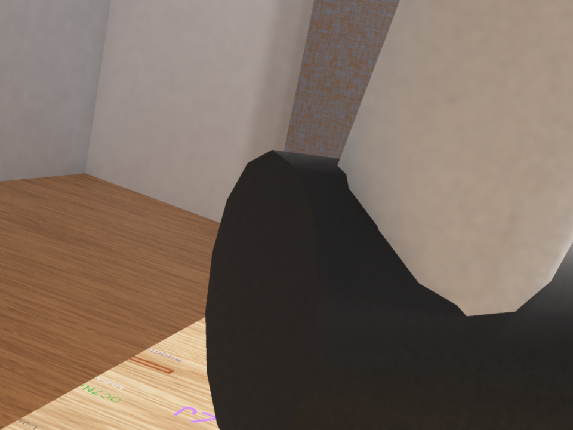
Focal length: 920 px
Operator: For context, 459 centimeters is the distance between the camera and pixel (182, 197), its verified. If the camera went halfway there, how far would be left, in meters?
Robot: 2.295 meters
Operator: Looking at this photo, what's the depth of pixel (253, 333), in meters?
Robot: 0.313 meters
